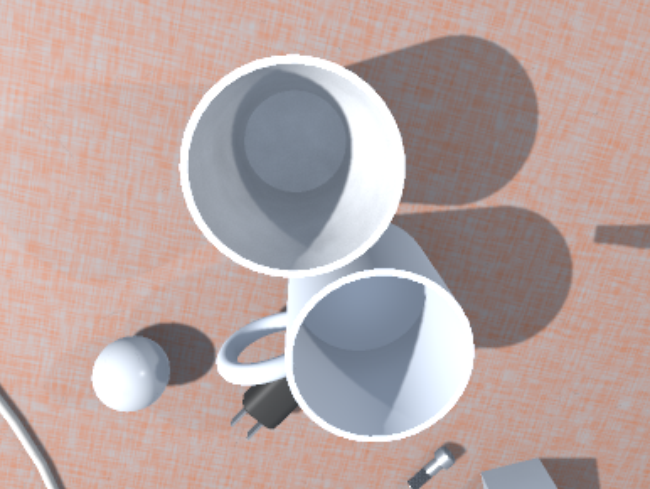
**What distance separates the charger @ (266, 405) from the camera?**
33 centimeters

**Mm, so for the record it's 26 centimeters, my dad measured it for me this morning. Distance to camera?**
26 centimeters

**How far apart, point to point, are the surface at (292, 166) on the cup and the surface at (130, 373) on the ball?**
11 centimeters

